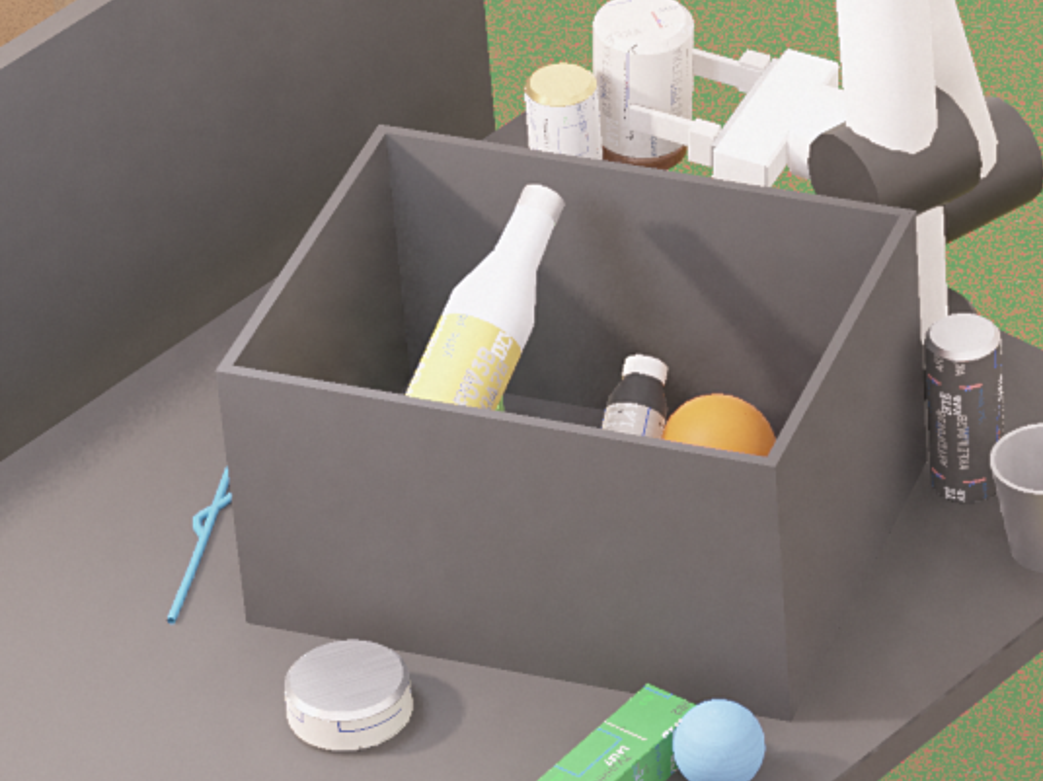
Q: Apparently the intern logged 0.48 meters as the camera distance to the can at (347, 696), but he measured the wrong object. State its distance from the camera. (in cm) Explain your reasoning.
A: True size ≈ 8.4 cm
Opposite edges: (285, 696), (410, 696)
Apparent size = 410 - 285 = 125 px
Focal length ≈ 6960 px
Distance from the camera = focal length × true size / apparent size = 6960 × 8.4 / 125 = 467.7 cm
